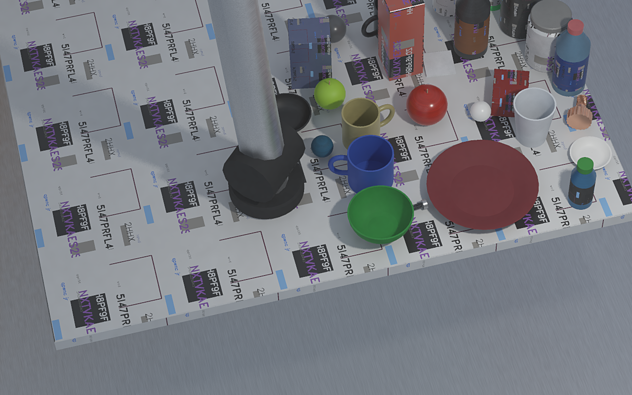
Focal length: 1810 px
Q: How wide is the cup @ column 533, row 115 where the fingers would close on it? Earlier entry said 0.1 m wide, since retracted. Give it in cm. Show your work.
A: Distance ≈ 337.3 cm
Opposite edges: (515, 117), (552, 117)
Span in the image = 552 - 515 = 37 px
Physical span = distance × span in the image / focal length = 337.3 × 37 / 1810 = 6.9 cm
